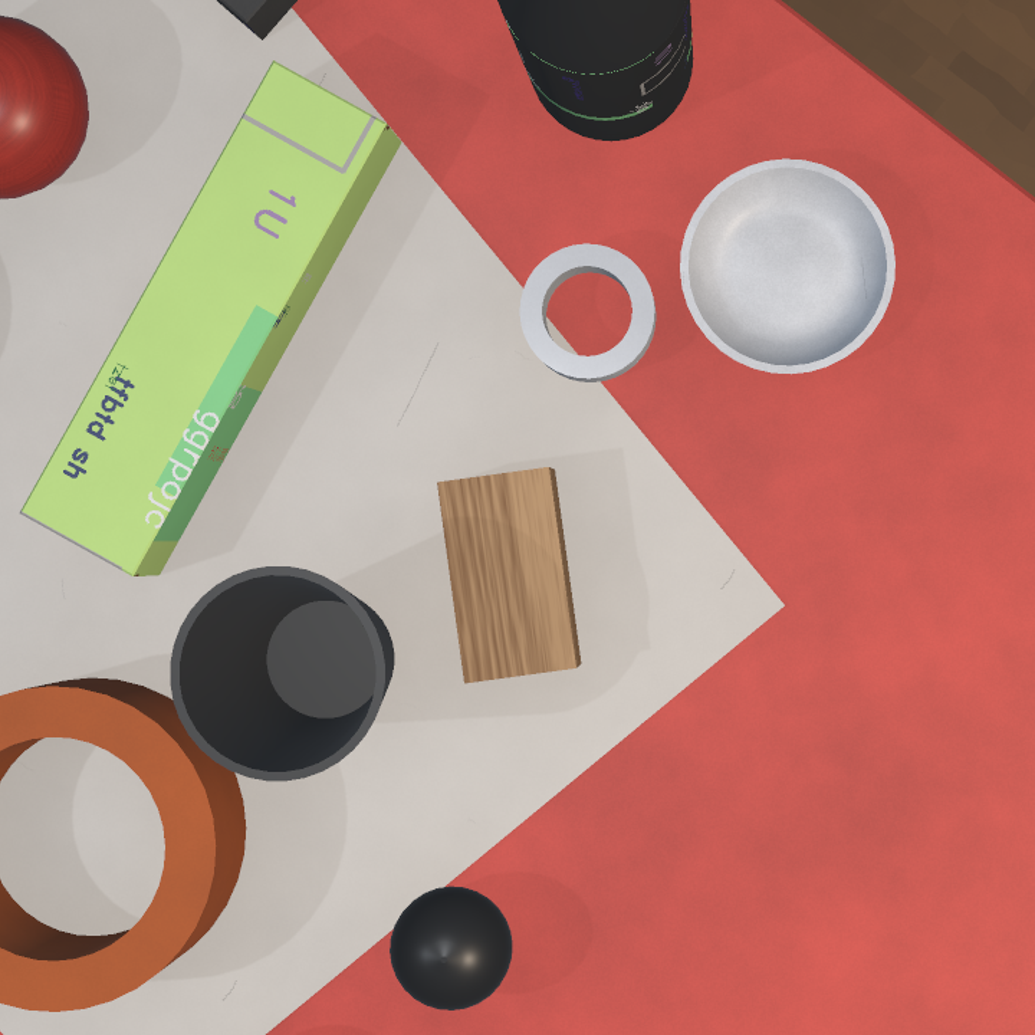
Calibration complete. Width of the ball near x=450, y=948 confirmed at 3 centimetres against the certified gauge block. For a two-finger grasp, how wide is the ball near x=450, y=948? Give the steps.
True size = 3.0 cm (your figure)
So the width is 3.0 cm.
